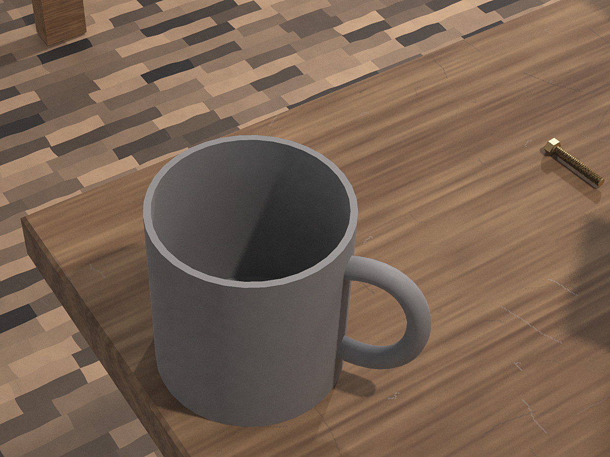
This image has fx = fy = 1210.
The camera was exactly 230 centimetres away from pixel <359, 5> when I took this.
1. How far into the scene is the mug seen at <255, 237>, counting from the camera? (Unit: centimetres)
61.1 centimetres.
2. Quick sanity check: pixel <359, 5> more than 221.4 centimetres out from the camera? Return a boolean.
true
